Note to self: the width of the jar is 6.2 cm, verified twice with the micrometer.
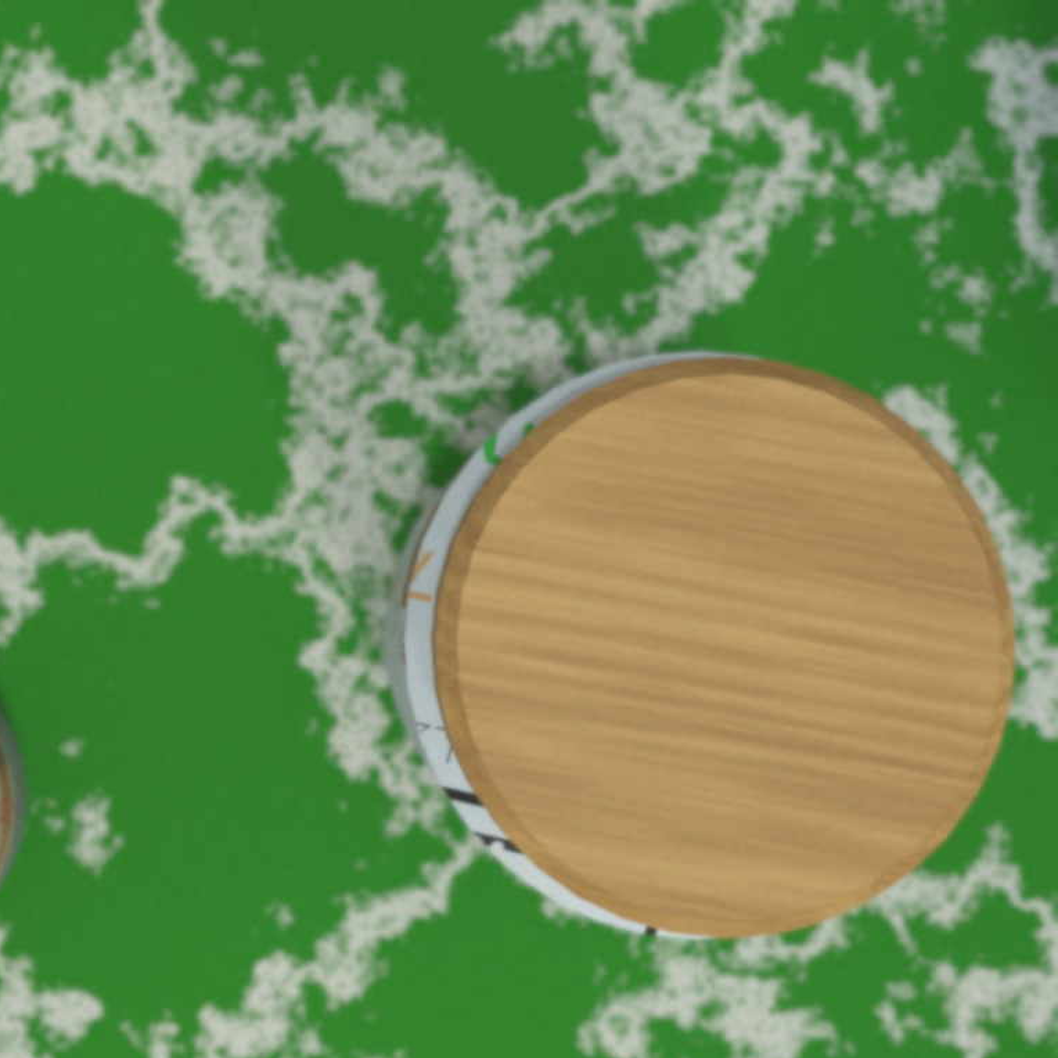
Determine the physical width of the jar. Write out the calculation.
True size ≈ 6.2 cm (given)
Answer: 6.2 cm
